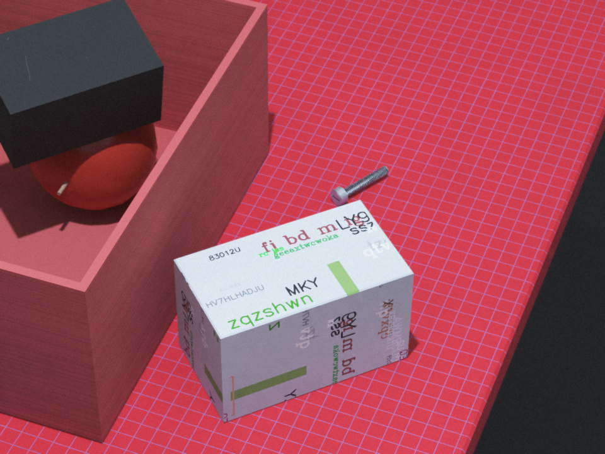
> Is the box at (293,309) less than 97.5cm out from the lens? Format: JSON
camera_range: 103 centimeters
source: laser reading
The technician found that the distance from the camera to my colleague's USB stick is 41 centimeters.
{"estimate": false}
